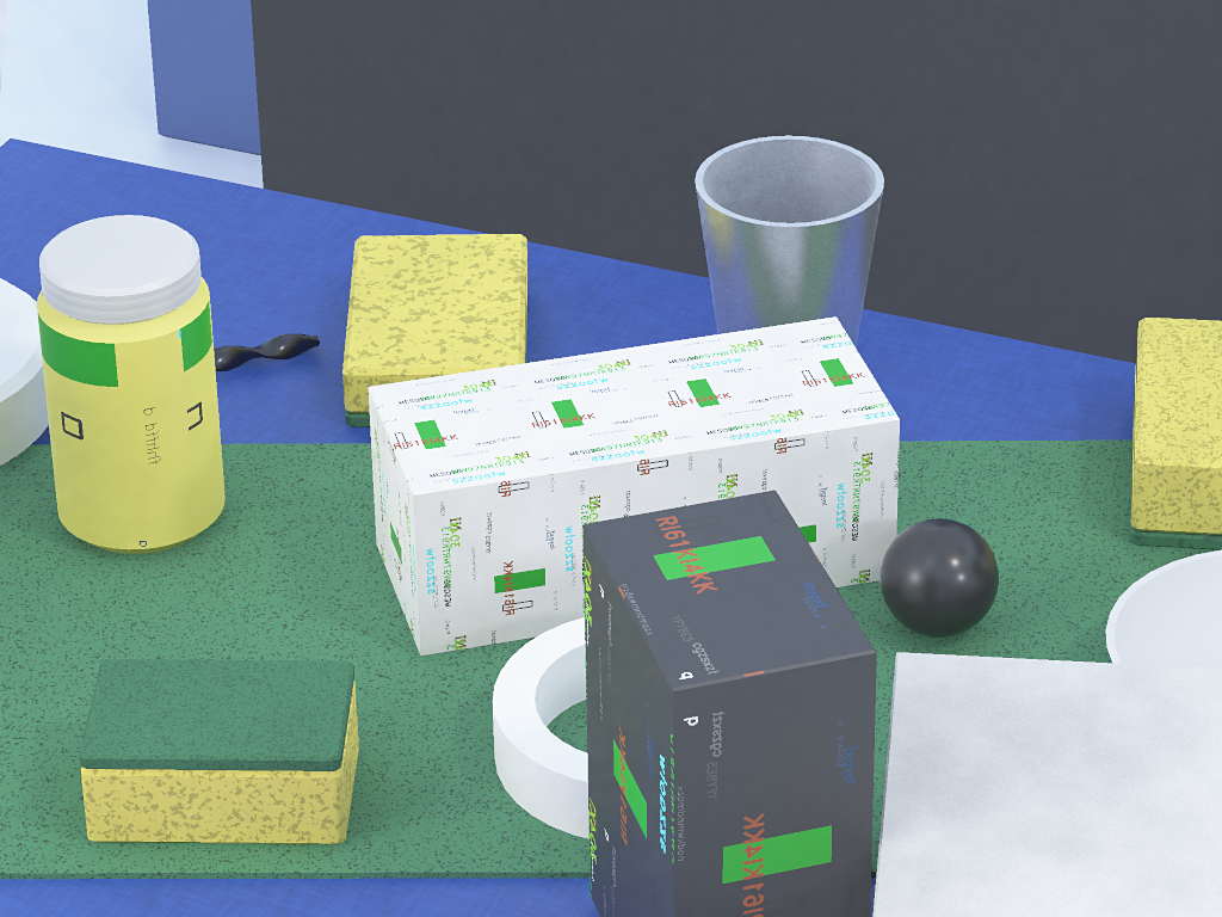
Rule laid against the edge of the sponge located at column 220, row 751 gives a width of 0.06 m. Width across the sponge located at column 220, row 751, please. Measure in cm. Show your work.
True size = 6.0 cm (as stated)
So the width is 6.0 cm.
